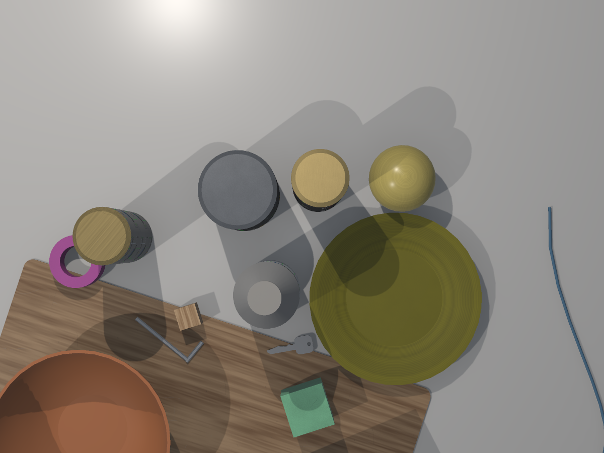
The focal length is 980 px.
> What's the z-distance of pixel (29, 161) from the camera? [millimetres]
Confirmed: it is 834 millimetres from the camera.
834
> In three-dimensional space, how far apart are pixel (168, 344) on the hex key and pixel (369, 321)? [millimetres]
170
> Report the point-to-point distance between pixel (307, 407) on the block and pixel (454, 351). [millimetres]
132
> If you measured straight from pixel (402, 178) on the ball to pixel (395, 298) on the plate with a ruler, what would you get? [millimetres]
110
